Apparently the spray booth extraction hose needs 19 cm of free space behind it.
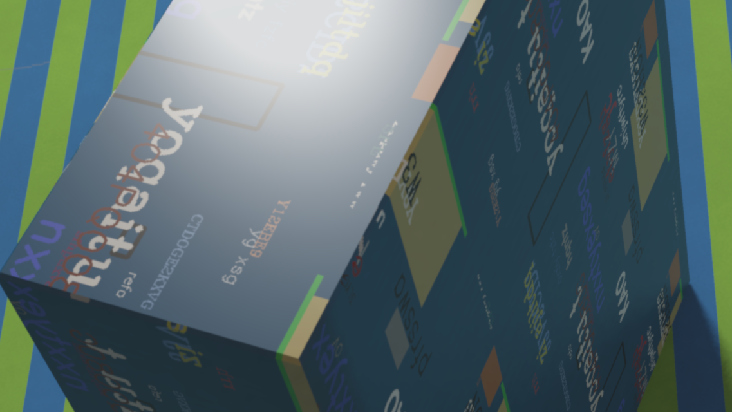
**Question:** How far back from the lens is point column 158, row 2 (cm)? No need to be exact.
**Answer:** 66 cm.

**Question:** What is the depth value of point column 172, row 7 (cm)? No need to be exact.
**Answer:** 36 cm.

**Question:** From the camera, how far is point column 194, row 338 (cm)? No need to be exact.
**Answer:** 32 cm.

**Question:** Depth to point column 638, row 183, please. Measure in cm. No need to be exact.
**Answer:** 47 cm.

